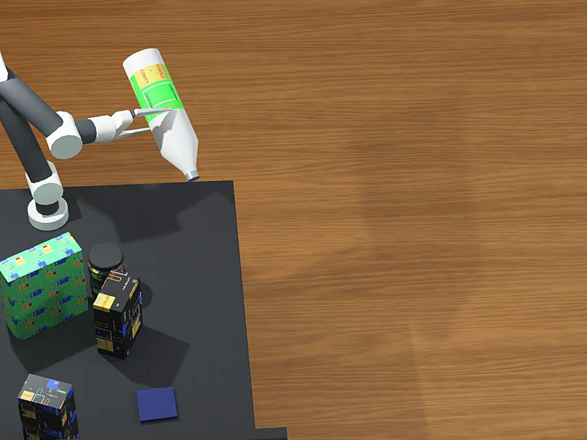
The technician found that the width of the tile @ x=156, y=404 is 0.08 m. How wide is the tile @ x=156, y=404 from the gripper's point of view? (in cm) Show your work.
Actual span ≈ 8.0 cm (your figure)
No estimate is needed, so the answer is 8.0 cm.
